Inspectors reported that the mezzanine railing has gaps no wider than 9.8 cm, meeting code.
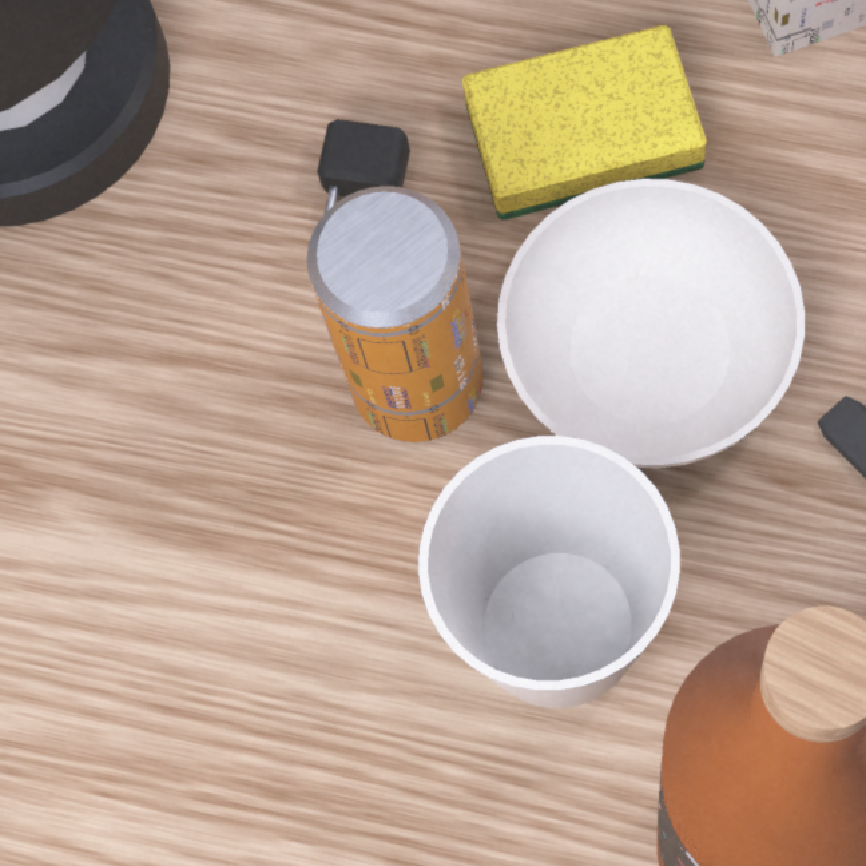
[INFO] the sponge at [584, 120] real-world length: 8.9 cm
